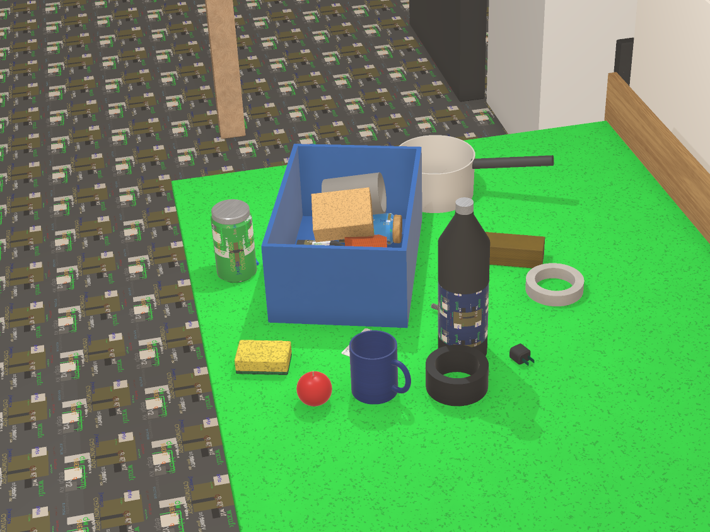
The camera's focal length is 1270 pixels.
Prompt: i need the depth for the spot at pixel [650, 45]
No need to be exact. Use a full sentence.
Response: The distance from the camera to the spot at pixel [650, 45] is 3.3 m.

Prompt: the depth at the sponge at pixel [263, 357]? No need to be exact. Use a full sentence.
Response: In camera coordinates, the sponge at pixel [263, 357] has a depth of 2.2 m.

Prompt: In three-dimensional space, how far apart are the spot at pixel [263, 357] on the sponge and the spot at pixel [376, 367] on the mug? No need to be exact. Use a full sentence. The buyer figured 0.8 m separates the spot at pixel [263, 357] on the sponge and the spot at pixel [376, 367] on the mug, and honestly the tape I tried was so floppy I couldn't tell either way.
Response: Between the spot at pixel [263, 357] on the sponge and the spot at pixel [376, 367] on the mug, the distance is 0.2 m.

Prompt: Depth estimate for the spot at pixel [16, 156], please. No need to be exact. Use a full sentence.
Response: The z-distance from the camera to the spot at pixel [16, 156] is 4.3 m.

